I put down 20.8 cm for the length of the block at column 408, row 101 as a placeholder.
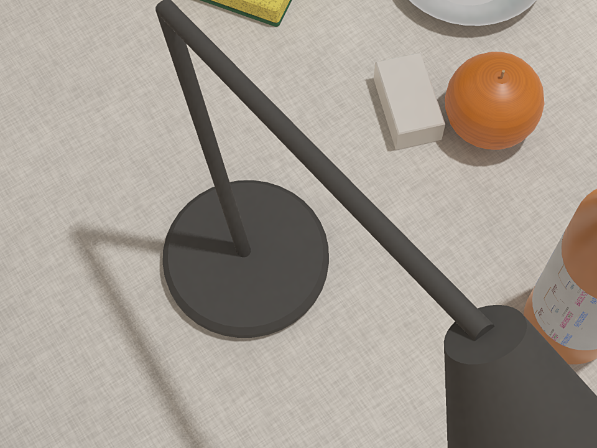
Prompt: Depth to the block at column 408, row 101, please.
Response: approx. 96.1 cm

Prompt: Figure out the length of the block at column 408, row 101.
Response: approx. 8 cm

